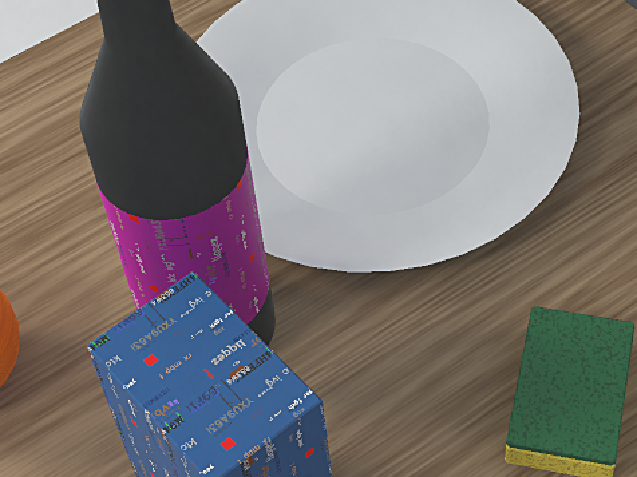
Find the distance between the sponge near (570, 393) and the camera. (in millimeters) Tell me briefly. Roughly 745 millimetres from the viewpoint.
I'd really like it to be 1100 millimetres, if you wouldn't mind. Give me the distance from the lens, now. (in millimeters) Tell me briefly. 745 millimetres, roughly.
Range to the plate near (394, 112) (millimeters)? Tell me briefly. Maybe 897 millimetres.
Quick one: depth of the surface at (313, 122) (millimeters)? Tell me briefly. Somewhere near 897 millimetres.
